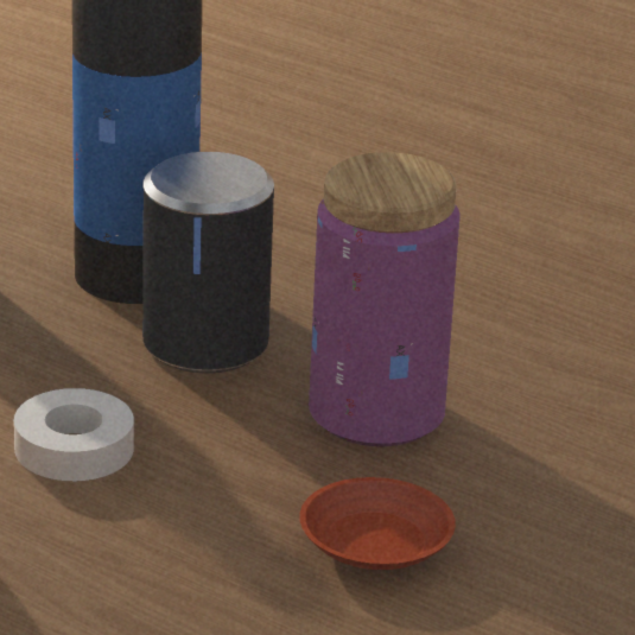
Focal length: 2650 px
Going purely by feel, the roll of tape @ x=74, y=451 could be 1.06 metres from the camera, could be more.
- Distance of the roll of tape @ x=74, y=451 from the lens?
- The camera is 1.44 metres from the roll of tape @ x=74, y=451.
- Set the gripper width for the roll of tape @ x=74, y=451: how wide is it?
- Probably around 0.06 metres.
